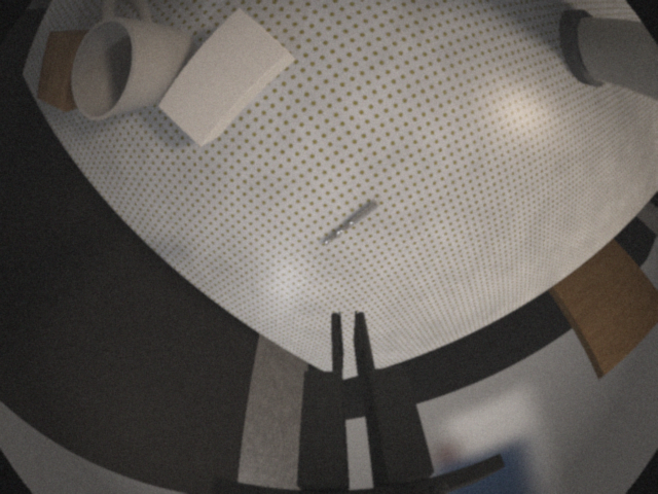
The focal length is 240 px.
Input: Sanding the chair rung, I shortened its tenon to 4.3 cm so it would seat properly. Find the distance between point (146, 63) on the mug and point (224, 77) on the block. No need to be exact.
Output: 5 cm
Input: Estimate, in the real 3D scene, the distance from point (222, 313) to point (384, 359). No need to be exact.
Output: 51 cm
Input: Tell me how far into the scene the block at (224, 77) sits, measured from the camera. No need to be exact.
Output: 12 cm
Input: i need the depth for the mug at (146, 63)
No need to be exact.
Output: 8 cm
